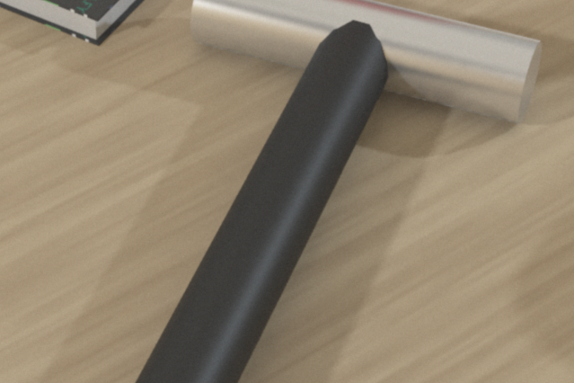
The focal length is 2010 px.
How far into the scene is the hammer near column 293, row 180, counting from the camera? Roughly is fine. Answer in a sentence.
I'd say 59 cm.
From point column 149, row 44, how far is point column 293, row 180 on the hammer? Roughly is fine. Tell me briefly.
Somewhere around 10 cm.
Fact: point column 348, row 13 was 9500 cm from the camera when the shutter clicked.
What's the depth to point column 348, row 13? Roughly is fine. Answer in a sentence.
It looks closer to 64 cm, so I'd double-check that 9500 cm.
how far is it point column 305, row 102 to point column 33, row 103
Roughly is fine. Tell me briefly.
About 9 cm apart.
